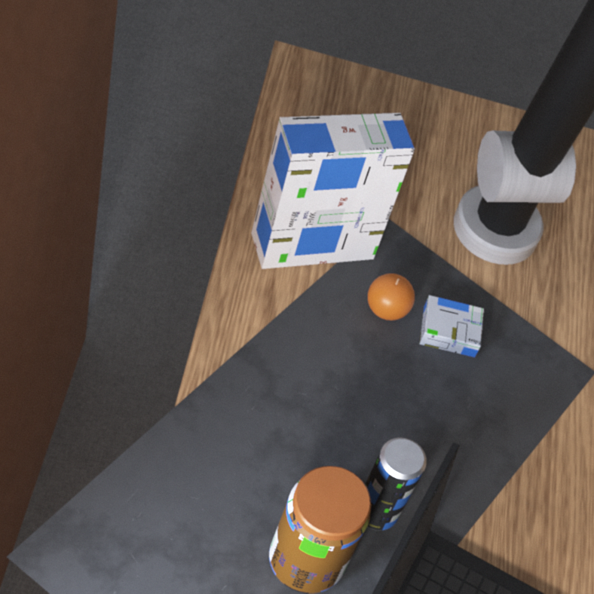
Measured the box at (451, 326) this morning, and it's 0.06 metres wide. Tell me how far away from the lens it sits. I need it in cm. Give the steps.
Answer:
Actual span = 6.0 cm (given)
Edges: (423, 319), (481, 333)
Apparent span = sqrt((481 - 423)**2 + (333 - 319)**2) = 60 px
Focal length ~ 1260 px
Depth = focal length * actual span / apparent span = 1260 * 6.0 / 60 = 126.0 cm
